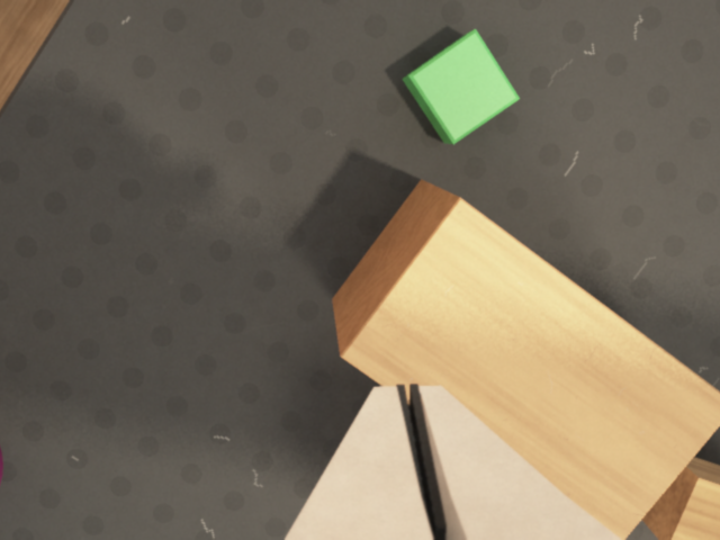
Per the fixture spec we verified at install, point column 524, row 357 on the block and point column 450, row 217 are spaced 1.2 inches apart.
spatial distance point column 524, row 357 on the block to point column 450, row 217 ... 1.2 inches
